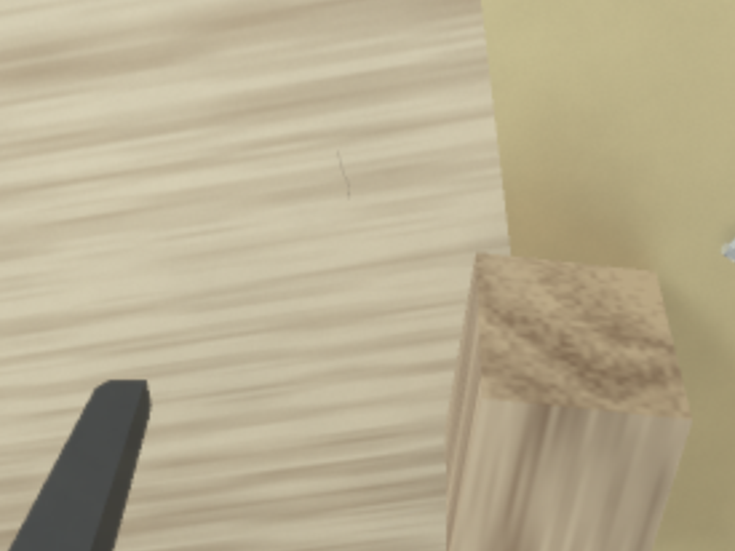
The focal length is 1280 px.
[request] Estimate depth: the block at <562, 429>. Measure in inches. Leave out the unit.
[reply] 10.1
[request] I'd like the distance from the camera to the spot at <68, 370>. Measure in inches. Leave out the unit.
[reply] 12.7
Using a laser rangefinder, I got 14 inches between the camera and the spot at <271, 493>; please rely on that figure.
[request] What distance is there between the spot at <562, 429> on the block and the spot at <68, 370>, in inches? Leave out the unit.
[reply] 5.3
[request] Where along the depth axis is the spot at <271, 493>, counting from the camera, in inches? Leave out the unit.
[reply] 14
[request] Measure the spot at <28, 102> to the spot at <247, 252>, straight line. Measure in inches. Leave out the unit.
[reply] 2.4
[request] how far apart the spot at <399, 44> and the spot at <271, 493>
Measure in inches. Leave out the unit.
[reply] 5.5
